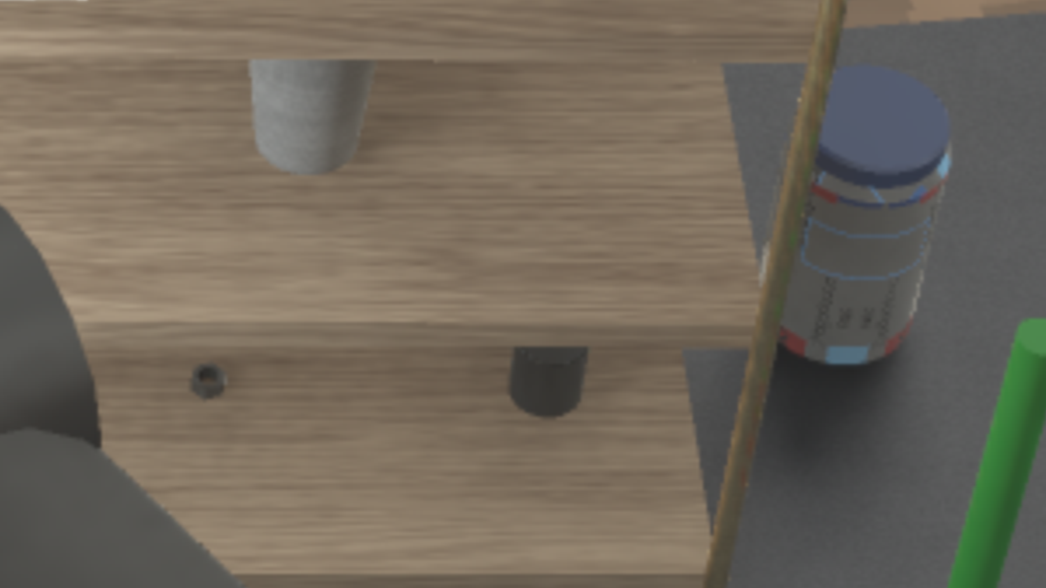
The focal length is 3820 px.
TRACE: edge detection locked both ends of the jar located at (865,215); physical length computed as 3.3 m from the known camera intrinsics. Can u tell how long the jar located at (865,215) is I think there's been a mix-up: it looks like 0.16 m, not 3.3 m.
